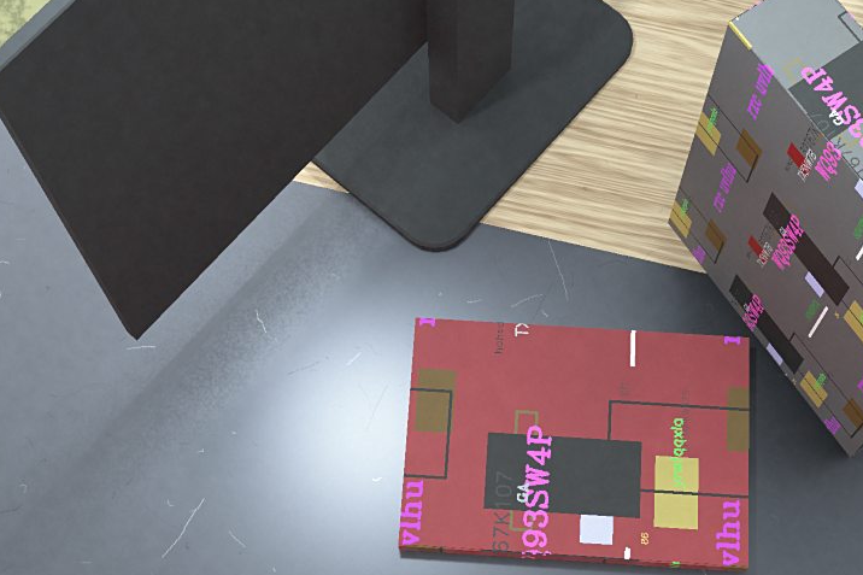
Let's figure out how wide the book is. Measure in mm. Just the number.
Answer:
146
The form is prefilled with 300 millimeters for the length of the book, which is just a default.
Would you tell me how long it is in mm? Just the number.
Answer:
213
